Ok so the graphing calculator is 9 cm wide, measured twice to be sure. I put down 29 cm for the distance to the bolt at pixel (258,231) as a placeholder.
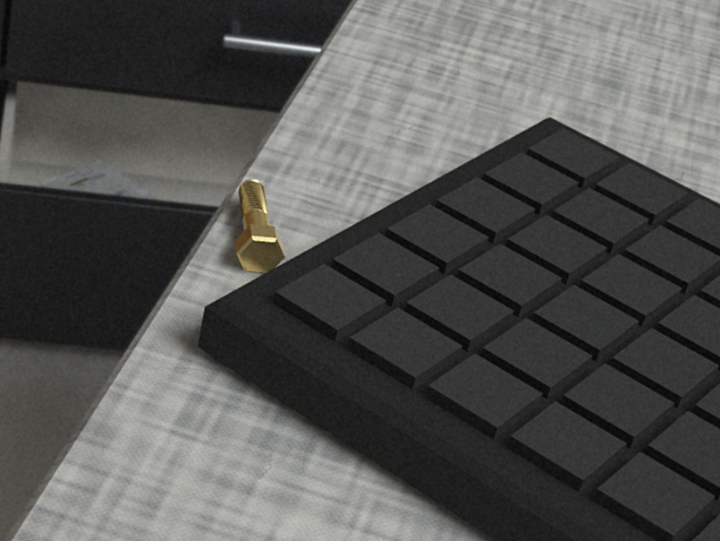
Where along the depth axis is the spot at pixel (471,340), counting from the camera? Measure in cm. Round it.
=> 36 cm
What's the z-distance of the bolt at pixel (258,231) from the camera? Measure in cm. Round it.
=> 39 cm
